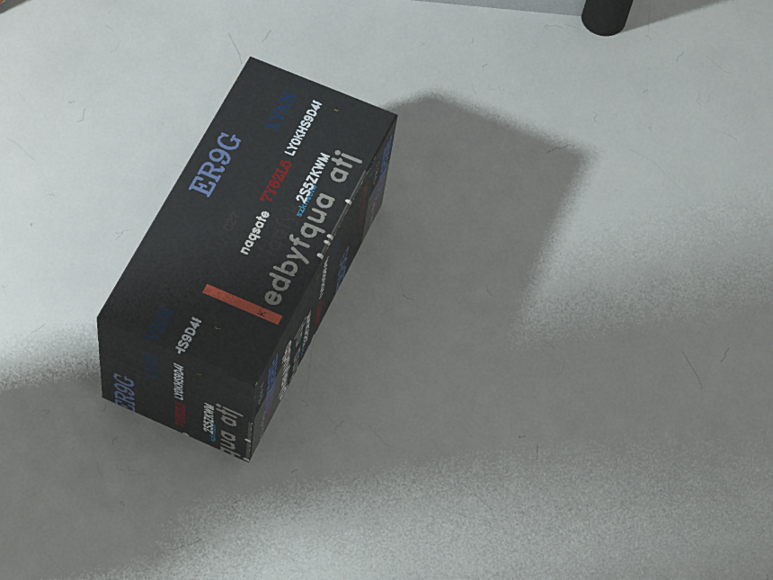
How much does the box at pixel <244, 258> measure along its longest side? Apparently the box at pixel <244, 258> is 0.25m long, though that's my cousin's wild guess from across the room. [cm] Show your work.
Distance from the camera ~ 71.5 cm
Opposite edges: (156, 421), (328, 87)
Apparent span = sqrt((328 - 156)**2 + (421 - 87)**2) = 376 px
Focal length ~ 1880 px
Physical span = distance from the camera * apparent span / focal length = 71.5 * 376 / 1880 = 14.3 cm
